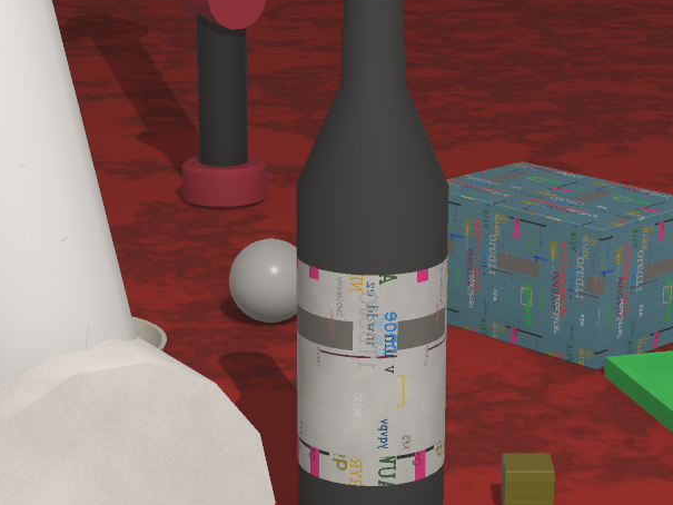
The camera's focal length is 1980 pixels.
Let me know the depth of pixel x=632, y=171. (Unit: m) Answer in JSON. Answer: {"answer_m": 1.807}
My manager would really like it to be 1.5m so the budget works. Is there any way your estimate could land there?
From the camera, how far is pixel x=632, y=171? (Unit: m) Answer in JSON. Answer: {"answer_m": 1.807}
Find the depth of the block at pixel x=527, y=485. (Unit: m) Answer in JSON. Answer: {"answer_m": 1.045}
